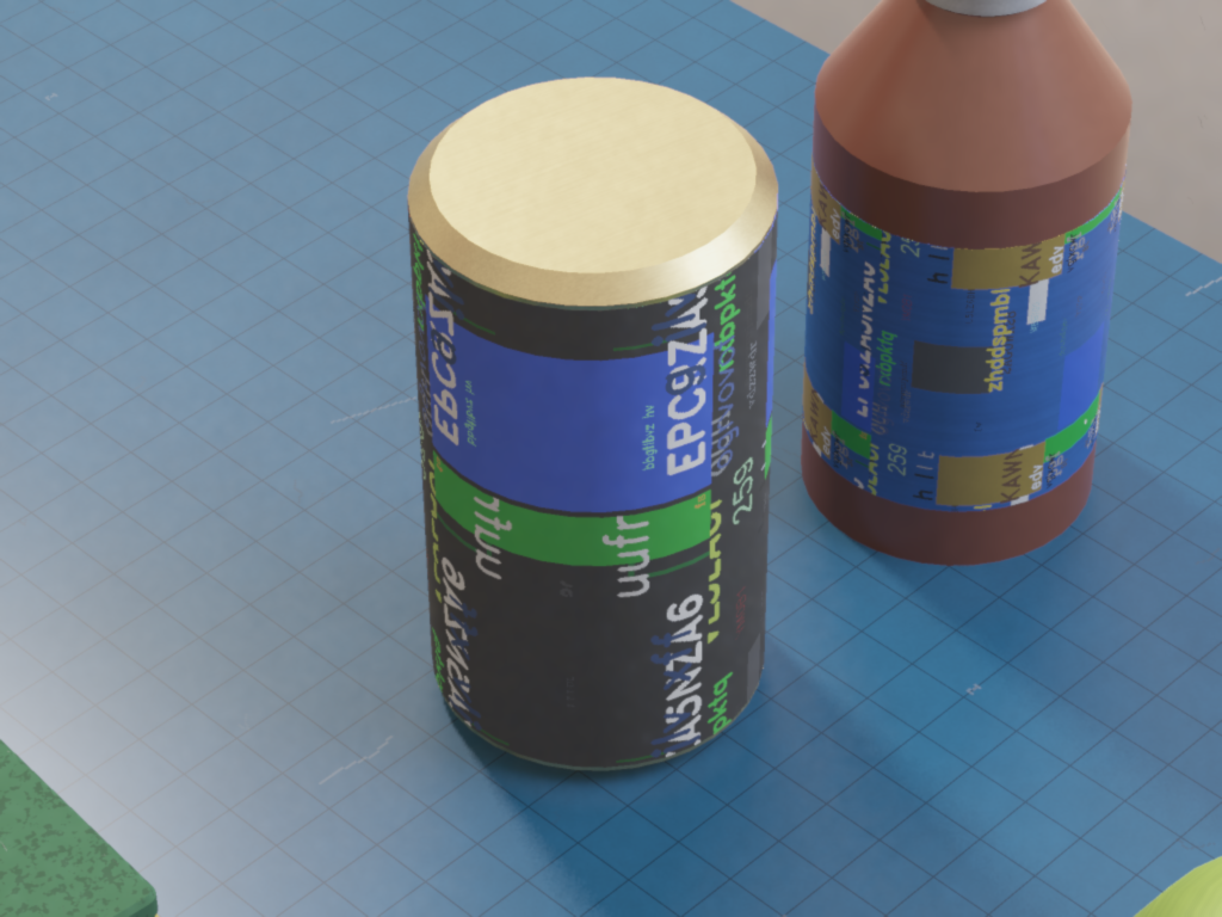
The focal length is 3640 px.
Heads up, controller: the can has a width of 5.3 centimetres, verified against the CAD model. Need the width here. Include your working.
True size = 5.3 cm (from the question)
Answer: 5.3 cm
